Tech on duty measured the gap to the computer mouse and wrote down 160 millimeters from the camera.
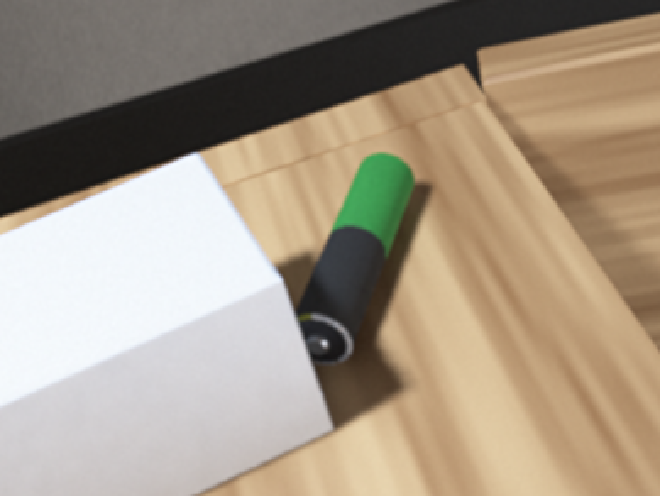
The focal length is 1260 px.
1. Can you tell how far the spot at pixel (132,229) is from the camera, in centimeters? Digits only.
18.7
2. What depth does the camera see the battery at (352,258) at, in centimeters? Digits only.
20.3
